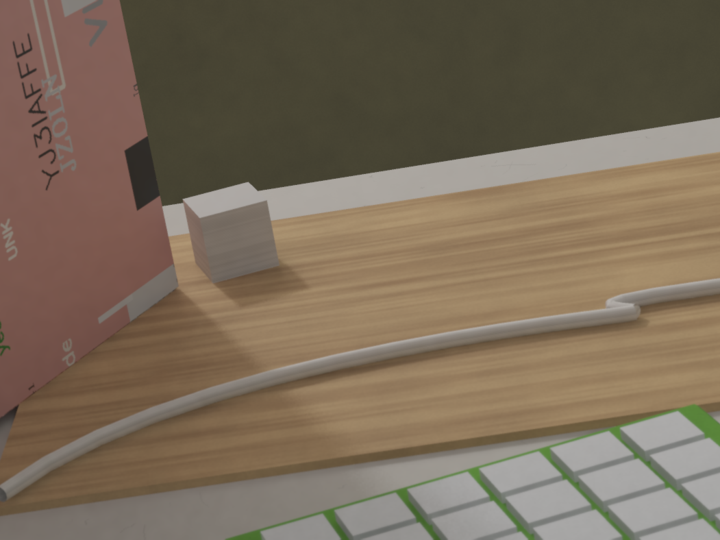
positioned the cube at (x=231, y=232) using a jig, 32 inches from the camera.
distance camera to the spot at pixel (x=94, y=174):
30.5 inches
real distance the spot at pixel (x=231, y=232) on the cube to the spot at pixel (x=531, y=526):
9.8 inches
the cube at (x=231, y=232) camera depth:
32 inches
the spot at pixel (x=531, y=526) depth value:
23.2 inches
